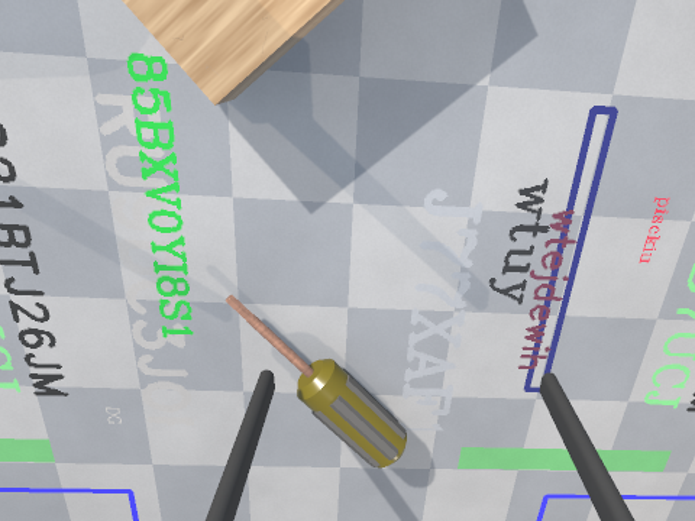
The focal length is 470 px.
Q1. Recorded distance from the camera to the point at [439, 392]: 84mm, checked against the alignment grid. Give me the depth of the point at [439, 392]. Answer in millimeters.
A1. 84mm

